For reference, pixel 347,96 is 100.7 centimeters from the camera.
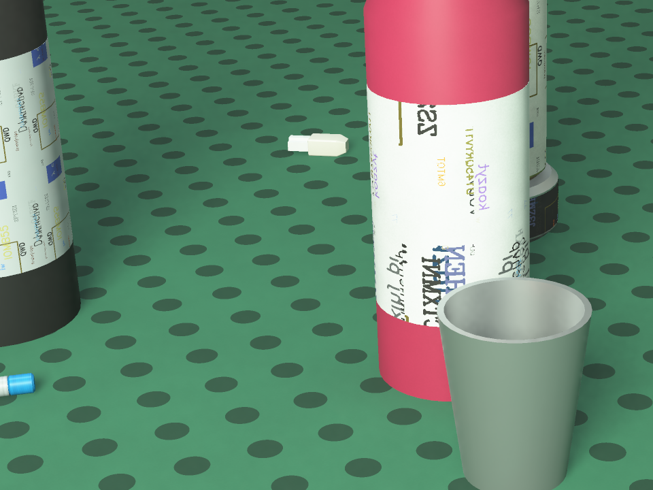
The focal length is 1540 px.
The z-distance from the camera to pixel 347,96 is 100.7 centimeters.
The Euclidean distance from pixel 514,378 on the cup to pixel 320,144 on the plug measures 39.1 centimeters.
